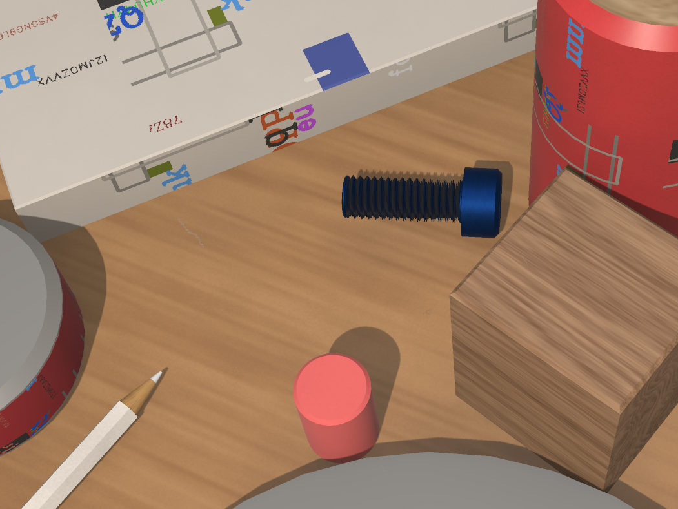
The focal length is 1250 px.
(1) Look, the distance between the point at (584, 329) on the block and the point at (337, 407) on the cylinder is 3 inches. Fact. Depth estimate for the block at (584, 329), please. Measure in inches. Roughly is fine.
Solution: ~12 inches
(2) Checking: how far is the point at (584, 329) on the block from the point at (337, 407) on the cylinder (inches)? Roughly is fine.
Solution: 3 inches
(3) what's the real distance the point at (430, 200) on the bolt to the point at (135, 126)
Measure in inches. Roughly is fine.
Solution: ~4 inches
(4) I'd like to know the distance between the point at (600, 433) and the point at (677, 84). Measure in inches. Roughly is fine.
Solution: ~4 inches
